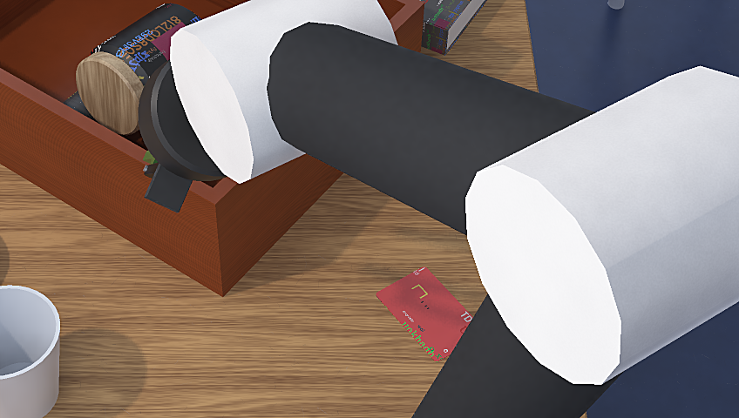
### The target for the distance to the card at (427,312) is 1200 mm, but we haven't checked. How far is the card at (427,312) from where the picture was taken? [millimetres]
1124

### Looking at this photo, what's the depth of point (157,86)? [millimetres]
817

